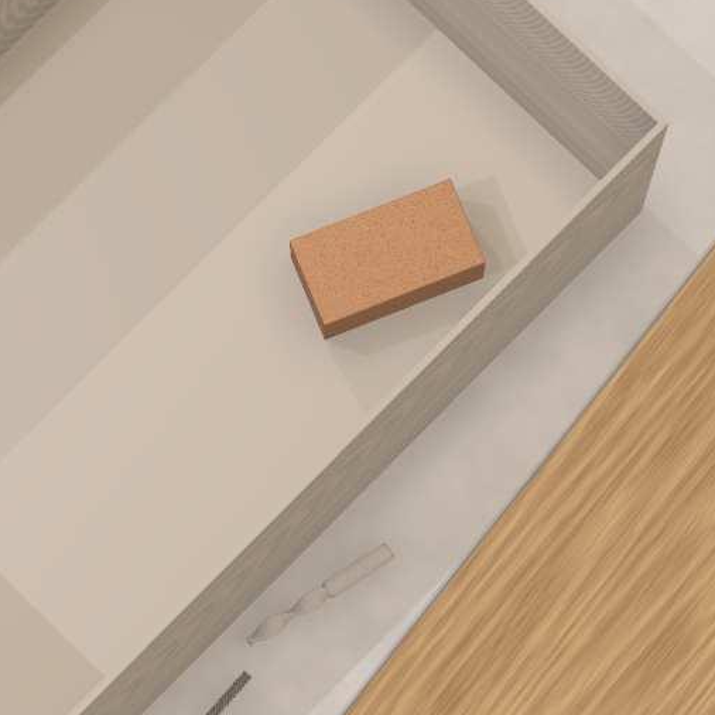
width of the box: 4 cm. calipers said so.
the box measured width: 4 cm
